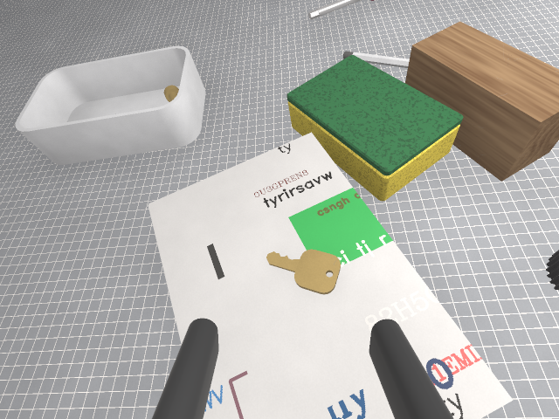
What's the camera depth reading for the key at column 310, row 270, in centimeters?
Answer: ~18 cm
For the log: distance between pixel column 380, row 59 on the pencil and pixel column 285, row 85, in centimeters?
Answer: ~9 cm
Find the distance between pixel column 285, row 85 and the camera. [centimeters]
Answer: ~32 cm
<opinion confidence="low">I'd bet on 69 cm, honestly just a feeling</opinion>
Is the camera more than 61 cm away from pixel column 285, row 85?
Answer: Nope
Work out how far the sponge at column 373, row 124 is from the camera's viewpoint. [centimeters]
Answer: ~23 cm
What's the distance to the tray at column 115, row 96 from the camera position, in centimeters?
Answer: ~35 cm
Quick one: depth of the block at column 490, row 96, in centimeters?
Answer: ~20 cm
